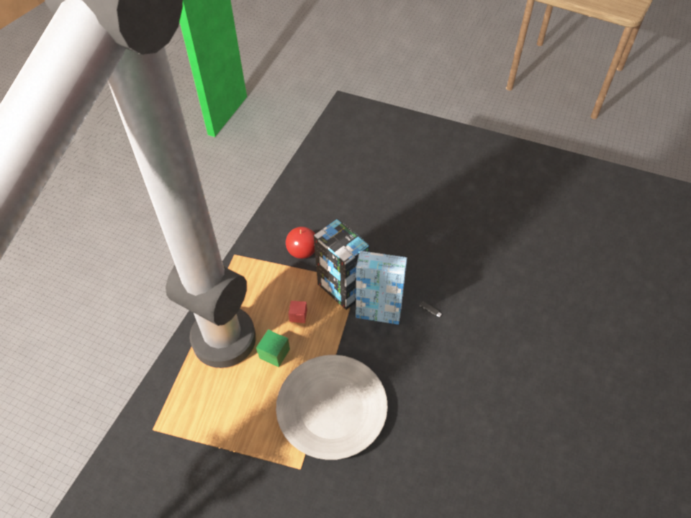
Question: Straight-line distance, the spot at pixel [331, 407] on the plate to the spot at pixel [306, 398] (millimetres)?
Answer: 49 mm

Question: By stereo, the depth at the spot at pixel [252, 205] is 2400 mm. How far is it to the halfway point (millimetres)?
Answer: 1200 mm

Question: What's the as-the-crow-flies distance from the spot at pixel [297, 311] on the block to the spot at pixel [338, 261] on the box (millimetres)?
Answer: 152 mm

